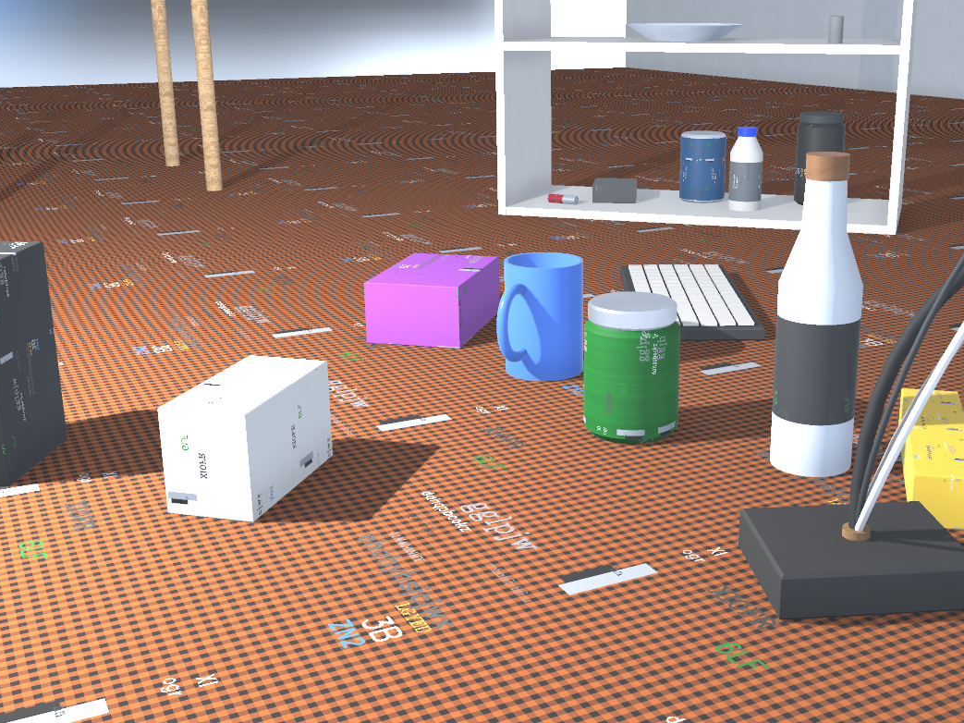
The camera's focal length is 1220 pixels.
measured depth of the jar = 93.1 cm
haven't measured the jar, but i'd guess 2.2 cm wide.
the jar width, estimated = 7.3 cm
